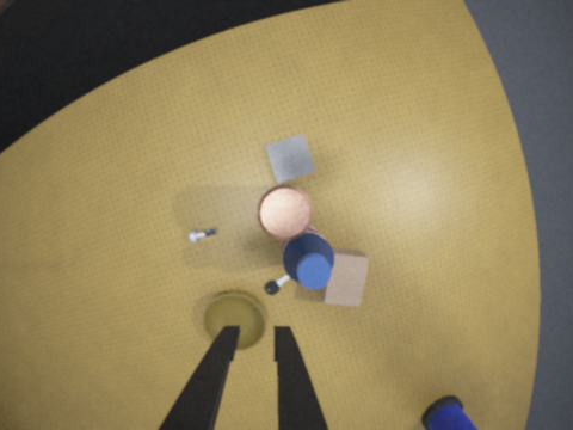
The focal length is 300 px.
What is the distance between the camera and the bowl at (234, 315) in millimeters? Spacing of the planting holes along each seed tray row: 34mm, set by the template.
416mm
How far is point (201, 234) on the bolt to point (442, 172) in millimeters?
366mm
